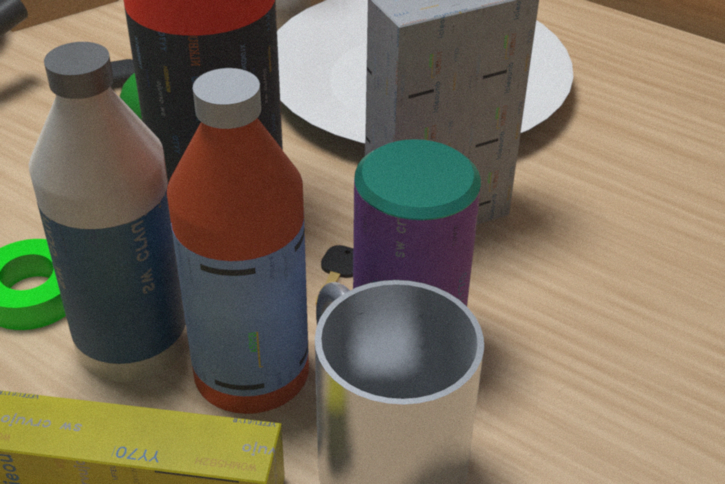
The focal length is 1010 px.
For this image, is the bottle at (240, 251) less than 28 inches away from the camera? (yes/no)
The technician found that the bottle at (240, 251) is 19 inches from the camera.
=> yes
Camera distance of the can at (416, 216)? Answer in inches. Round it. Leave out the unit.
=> 20
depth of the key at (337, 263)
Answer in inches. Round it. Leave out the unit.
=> 26
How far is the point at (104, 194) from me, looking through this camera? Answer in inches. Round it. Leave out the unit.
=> 19
